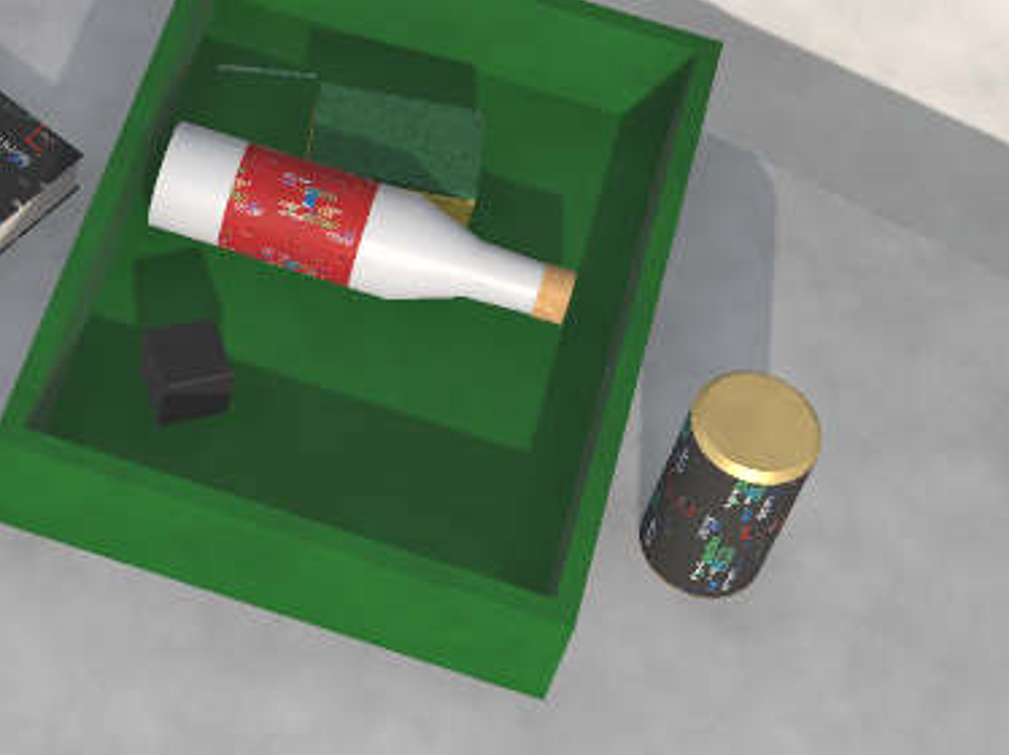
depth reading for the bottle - 5.3 feet
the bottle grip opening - 0.2 feet
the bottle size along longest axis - 0.8 feet
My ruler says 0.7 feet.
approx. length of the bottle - 0.7 feet
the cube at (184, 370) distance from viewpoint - 4.8 feet
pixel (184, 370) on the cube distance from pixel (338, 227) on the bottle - 0.4 feet
